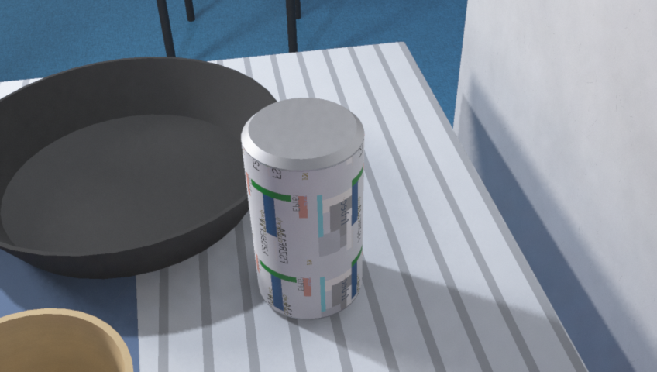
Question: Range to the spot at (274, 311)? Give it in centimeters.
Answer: 43.1 cm

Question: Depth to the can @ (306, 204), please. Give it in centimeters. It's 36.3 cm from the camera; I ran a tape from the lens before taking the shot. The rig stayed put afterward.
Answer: 36.3 cm

